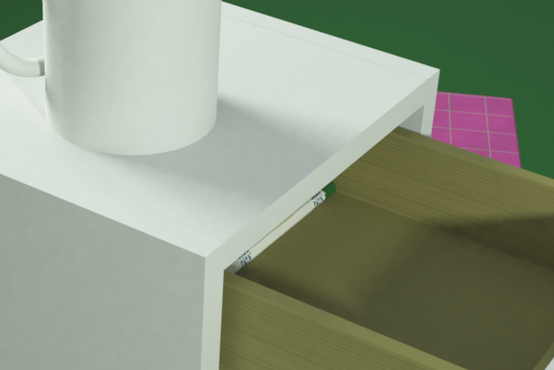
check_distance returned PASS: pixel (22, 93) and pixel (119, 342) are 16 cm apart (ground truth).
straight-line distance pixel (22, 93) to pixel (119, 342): 16 cm
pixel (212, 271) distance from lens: 64.5 cm
